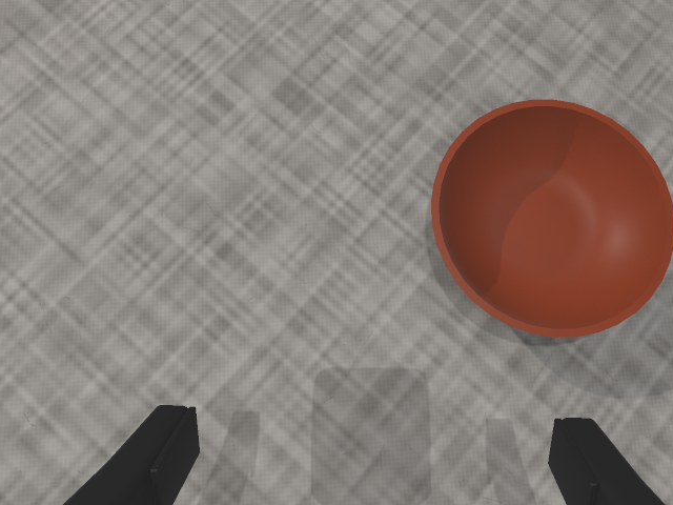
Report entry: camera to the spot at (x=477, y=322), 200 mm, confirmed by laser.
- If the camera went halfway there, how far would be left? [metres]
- 0.1 m.
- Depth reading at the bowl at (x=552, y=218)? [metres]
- 0.203 m.
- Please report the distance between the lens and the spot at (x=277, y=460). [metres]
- 0.193 m.
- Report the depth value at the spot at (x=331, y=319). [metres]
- 0.203 m.
